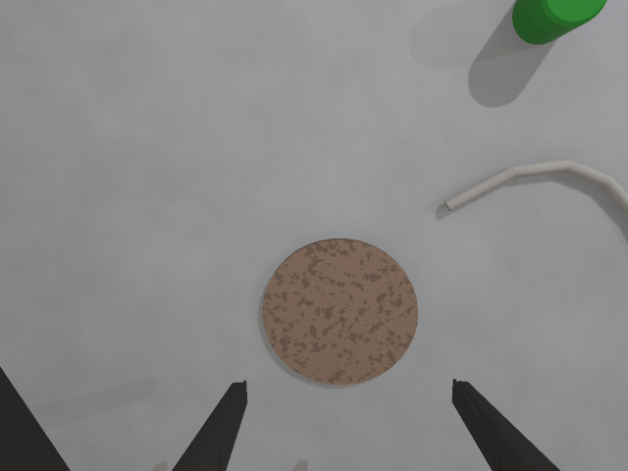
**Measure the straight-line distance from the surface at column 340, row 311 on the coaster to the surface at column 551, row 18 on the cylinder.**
Estimated: 17 centimeters.

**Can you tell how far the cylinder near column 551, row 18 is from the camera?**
Somewhere near 15 centimeters.

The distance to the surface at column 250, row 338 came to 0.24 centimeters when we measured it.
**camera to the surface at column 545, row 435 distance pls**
I'd say 22 centimeters.

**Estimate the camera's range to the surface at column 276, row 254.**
That's 20.5 centimeters.

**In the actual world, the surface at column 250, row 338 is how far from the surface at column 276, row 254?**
The distance is about 5.5 centimeters.

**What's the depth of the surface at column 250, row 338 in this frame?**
About 21.7 centimeters, going by the photo. Is 0.24 centimeters a typo?

